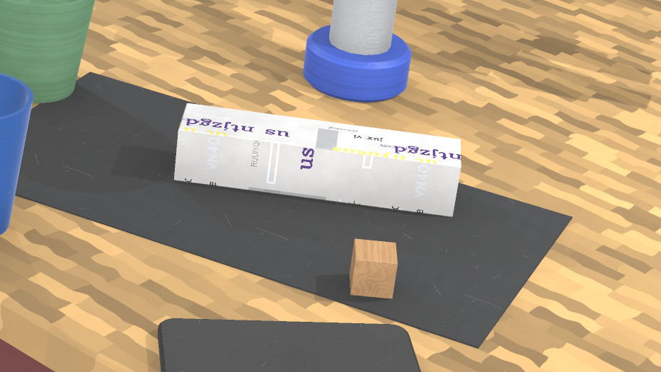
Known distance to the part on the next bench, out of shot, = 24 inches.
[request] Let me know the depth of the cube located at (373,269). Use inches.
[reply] 44.2
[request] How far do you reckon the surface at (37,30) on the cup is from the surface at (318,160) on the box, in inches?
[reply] 9.2
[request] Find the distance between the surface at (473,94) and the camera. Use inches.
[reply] 56.6
